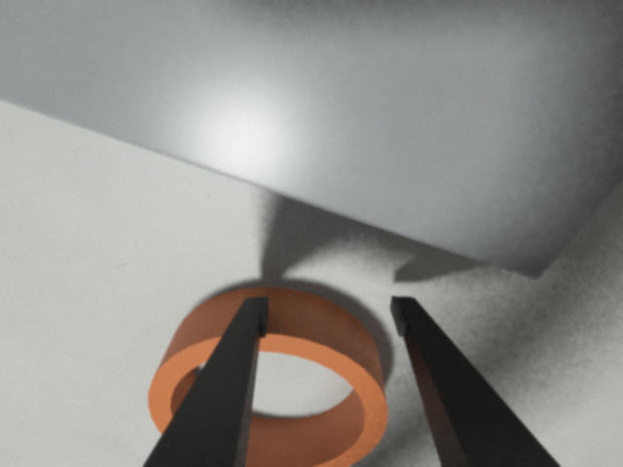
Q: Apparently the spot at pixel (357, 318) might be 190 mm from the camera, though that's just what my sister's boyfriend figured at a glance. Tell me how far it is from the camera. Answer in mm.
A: 145 mm
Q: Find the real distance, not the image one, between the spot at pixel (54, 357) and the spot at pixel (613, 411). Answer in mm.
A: 261 mm
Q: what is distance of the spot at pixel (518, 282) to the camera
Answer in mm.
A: 133 mm
